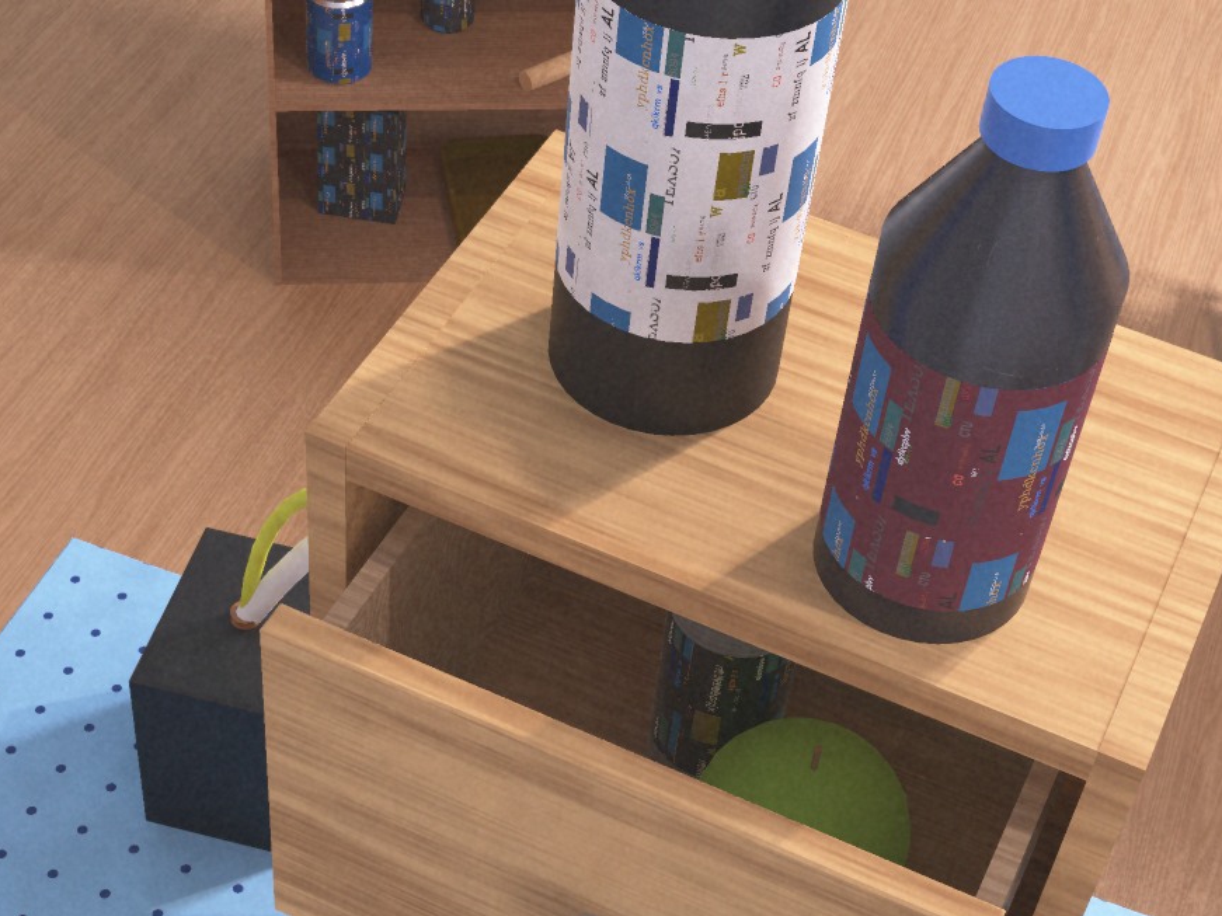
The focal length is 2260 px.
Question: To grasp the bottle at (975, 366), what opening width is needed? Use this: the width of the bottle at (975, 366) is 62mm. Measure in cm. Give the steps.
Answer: True size: about 6.2 cm, as given
Answer: 6.2 cm
